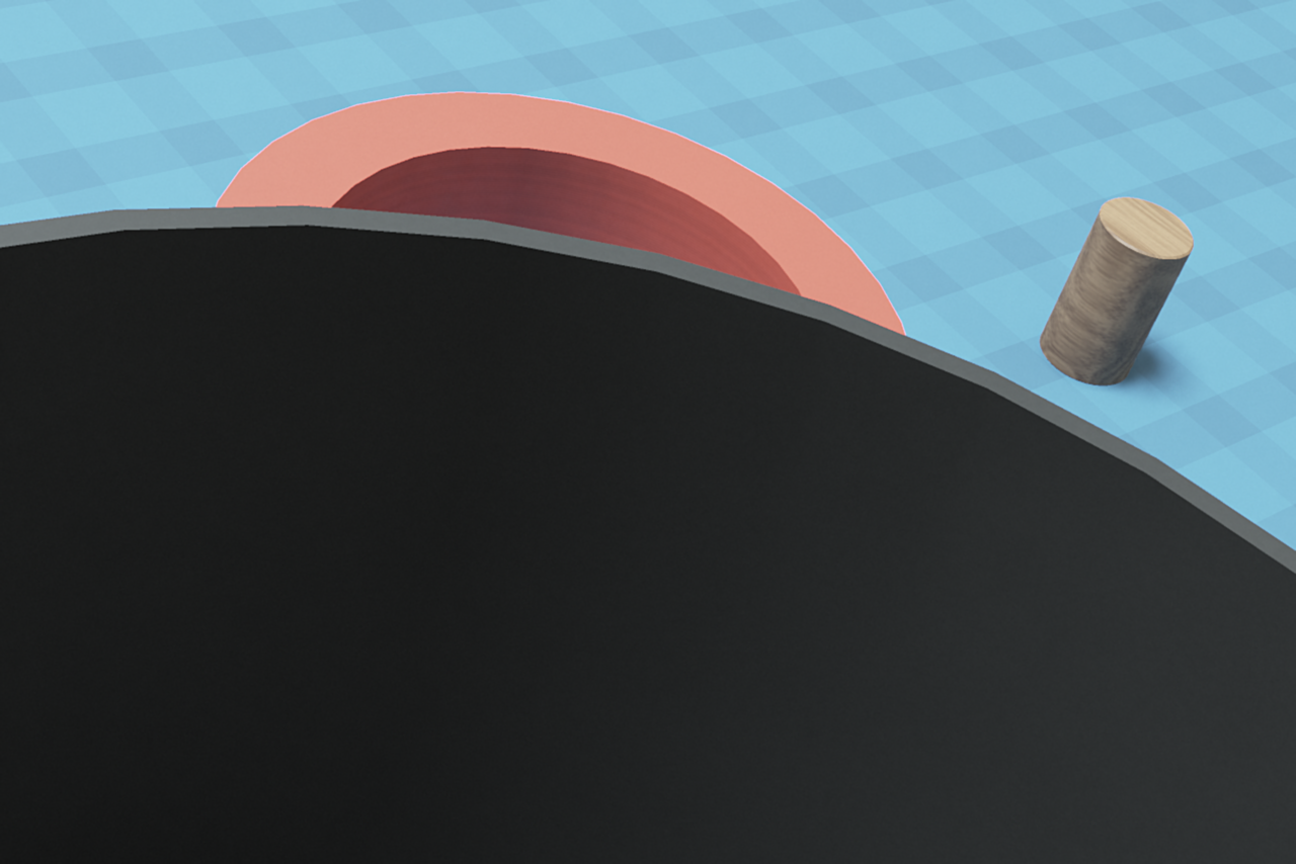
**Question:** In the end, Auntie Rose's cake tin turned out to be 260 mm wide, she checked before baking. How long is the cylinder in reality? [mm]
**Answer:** 36 mm

